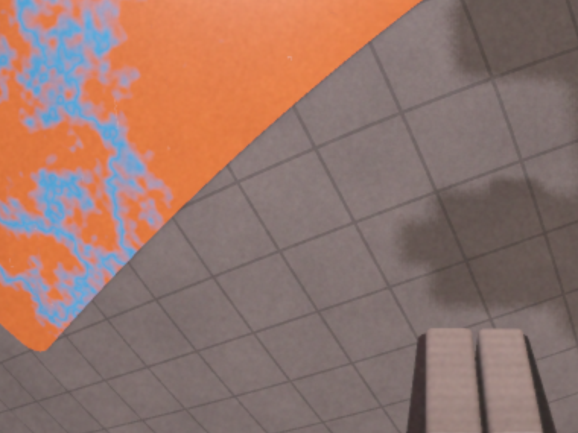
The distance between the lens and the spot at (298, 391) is 25 centimeters.
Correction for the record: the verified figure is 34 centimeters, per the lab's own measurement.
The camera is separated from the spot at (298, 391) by 34 centimeters.
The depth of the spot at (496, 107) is 23 centimeters.
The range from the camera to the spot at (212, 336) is 33 centimeters.
